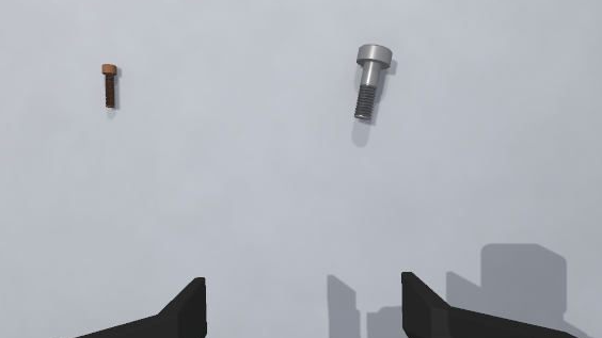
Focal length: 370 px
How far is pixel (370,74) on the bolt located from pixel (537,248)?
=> about 17 centimeters
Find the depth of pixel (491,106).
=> about 25.4 centimeters
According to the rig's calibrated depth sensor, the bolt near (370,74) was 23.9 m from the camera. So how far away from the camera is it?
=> About 23.9 centimeters, going by the photo. Is 23.9 m a typo?
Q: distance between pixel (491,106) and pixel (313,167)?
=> about 13.3 centimeters
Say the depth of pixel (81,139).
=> about 26 centimeters
